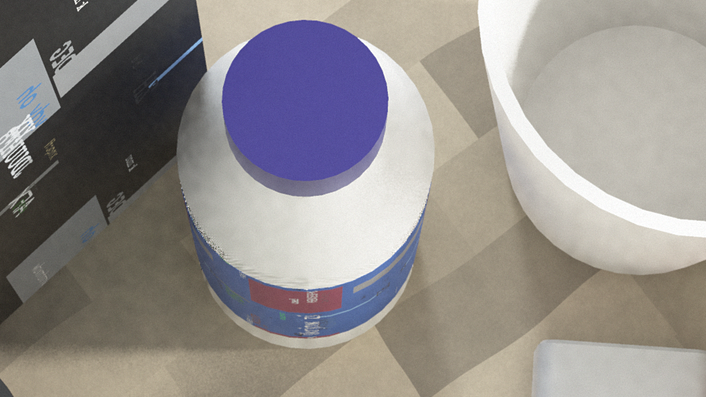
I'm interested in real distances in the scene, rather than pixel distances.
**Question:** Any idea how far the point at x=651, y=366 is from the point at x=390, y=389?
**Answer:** 60 mm.

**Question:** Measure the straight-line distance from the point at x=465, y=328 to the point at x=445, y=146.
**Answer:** 43 mm.

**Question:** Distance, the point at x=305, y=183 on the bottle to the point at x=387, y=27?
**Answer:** 143 mm.

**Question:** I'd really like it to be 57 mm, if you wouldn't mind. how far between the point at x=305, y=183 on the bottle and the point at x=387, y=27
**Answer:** 143 mm.

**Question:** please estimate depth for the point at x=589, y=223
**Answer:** 487 mm.

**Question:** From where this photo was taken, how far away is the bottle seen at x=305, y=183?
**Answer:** 437 mm.

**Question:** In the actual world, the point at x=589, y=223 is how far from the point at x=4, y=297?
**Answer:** 136 mm.

